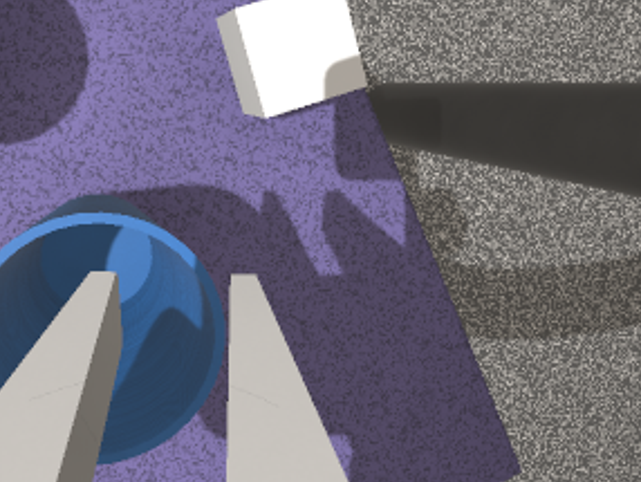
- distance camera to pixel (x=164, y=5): 270mm.
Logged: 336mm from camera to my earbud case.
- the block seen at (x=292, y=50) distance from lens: 250mm.
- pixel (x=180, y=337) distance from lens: 232mm.
